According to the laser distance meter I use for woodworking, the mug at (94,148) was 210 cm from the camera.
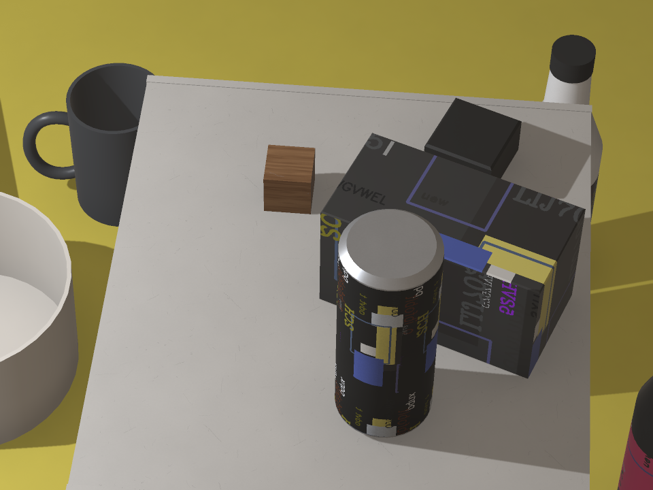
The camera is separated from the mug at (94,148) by 210 cm.
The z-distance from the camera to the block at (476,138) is 166.4 cm.
